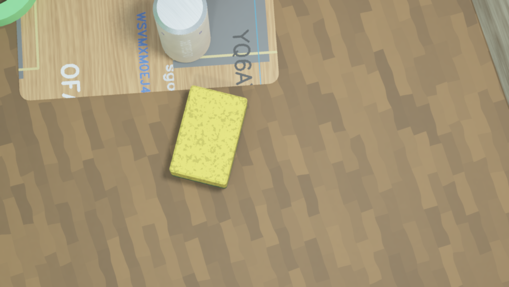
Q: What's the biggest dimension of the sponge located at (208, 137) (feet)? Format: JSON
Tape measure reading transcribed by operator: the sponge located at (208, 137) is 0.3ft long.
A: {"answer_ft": 0.3}
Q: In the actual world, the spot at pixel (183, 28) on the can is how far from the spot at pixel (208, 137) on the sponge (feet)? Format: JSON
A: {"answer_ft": 0.4}
